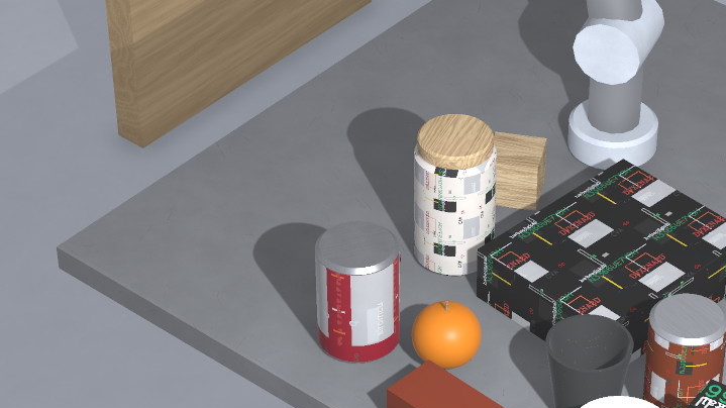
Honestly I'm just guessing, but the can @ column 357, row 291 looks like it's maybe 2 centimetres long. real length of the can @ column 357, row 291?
13 centimetres

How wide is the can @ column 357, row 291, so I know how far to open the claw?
7 centimetres

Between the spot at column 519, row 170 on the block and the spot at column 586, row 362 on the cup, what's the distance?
27 centimetres

